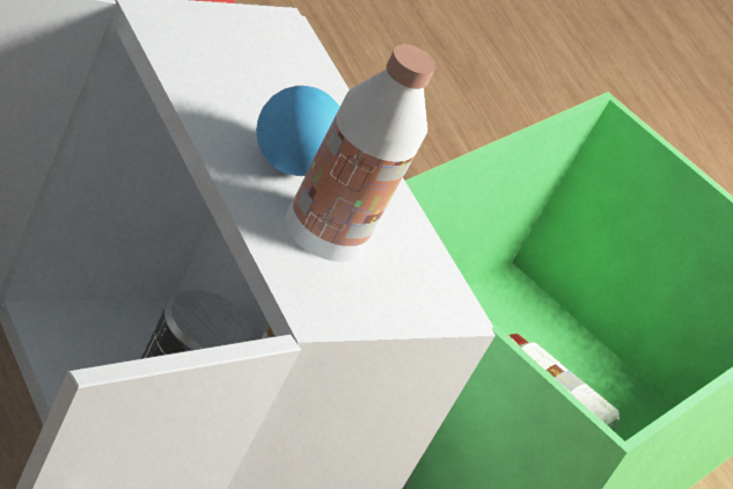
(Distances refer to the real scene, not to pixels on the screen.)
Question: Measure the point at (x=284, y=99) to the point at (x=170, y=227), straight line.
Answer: 0.33 m

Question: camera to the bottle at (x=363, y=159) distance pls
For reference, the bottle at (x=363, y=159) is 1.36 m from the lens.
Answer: 1.36 m

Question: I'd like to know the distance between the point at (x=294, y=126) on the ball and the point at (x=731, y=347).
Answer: 0.67 m

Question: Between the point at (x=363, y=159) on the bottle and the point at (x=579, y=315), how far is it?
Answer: 0.72 m

